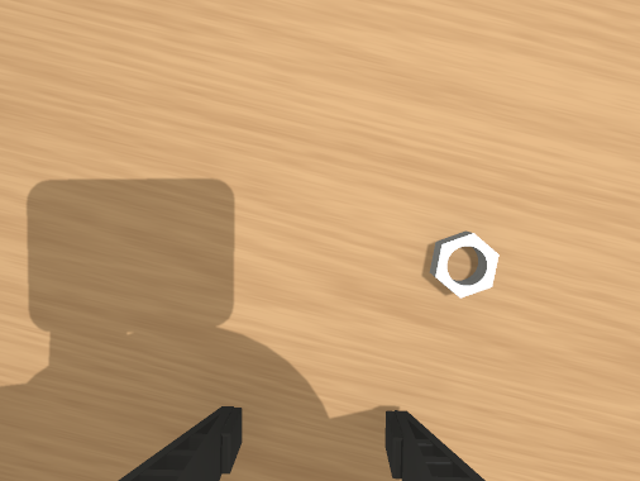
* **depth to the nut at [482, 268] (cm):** 11.4
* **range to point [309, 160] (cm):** 11.6
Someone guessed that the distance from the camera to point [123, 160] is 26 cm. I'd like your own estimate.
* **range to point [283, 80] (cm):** 11.5
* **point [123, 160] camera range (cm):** 11.7
